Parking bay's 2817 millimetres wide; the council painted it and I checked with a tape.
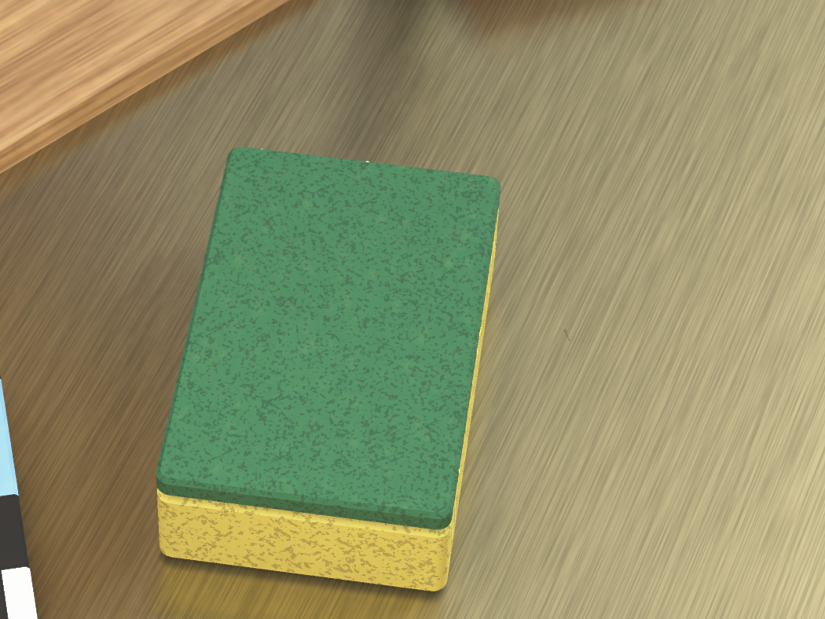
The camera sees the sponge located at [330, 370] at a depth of 689 millimetres.
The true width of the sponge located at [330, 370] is 66 millimetres.
